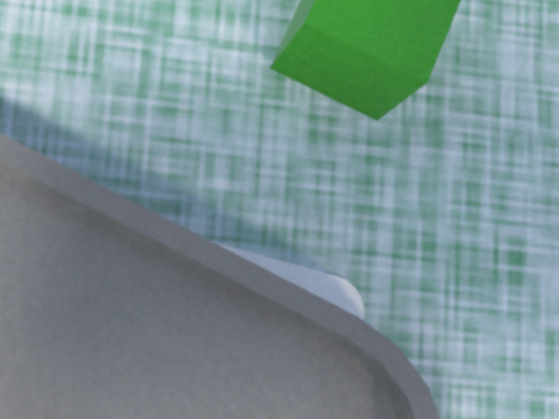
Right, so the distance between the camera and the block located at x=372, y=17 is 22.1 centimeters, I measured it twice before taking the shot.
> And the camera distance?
22.1 centimeters
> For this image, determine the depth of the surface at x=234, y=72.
24.4 centimeters
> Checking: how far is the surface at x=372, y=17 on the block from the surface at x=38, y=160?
8.5 centimeters
